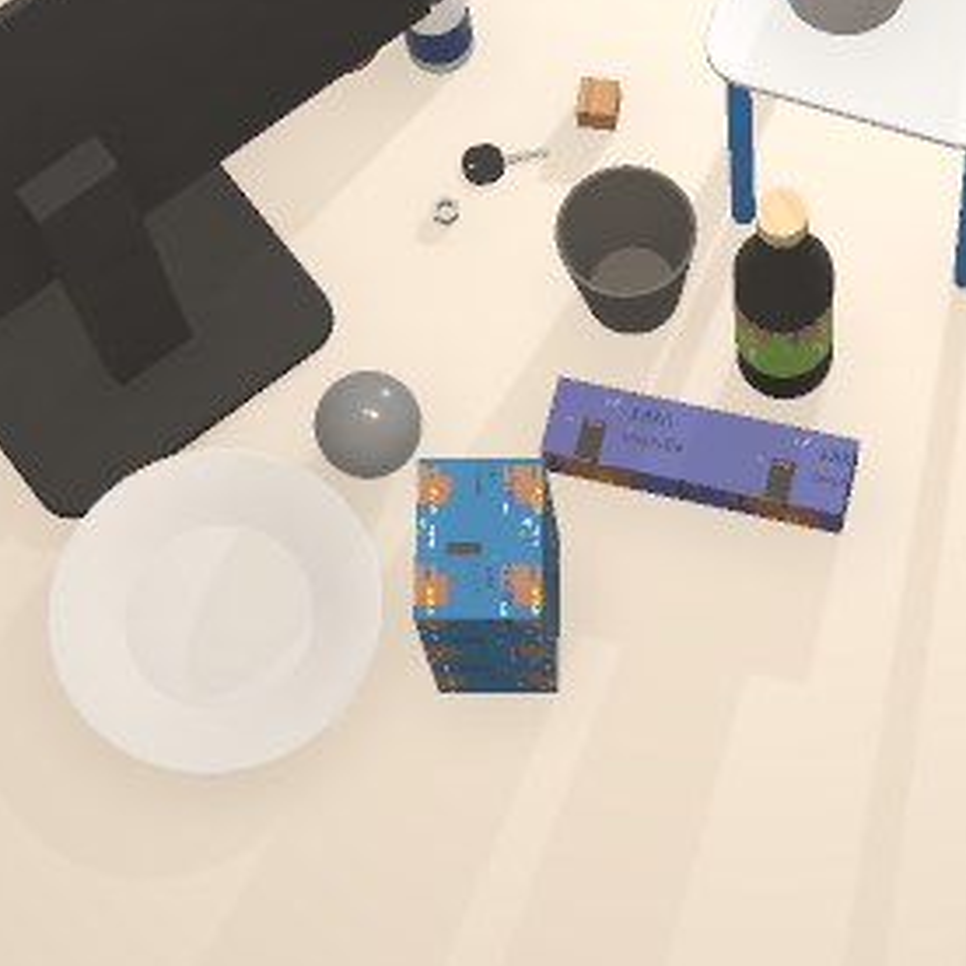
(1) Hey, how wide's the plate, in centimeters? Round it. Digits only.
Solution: 20
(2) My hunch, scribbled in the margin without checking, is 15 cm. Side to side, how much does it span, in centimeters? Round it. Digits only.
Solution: 20
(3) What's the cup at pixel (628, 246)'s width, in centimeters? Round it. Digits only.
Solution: 9
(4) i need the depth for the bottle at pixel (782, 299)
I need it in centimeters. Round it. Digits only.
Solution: 215
